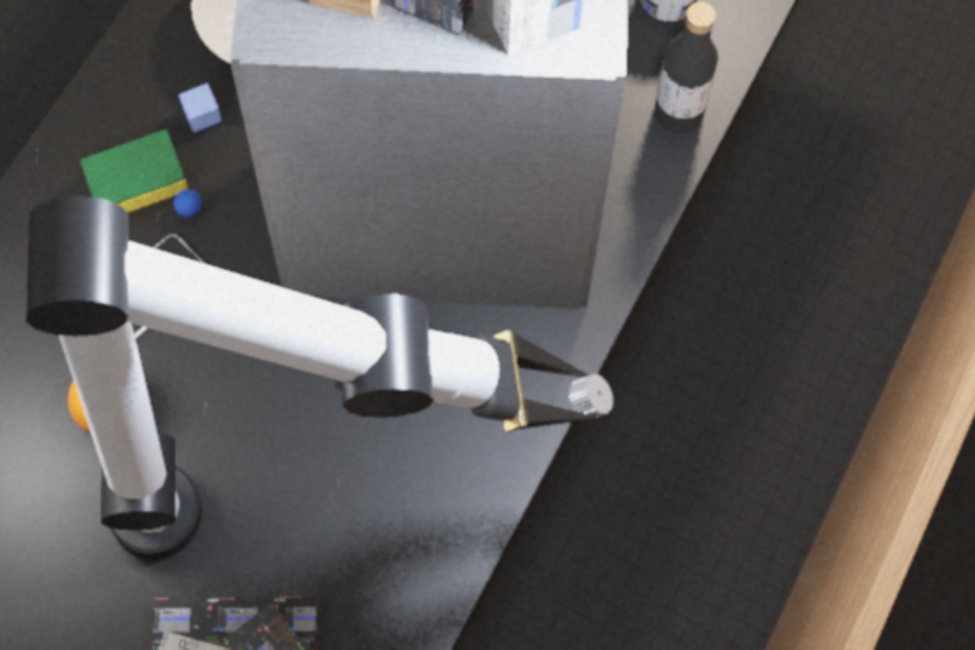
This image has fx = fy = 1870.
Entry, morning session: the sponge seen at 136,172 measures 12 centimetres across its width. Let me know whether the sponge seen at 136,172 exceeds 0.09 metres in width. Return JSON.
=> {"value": true}
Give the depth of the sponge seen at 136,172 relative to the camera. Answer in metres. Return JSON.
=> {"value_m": 2.51}
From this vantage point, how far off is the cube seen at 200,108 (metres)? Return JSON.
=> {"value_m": 2.55}
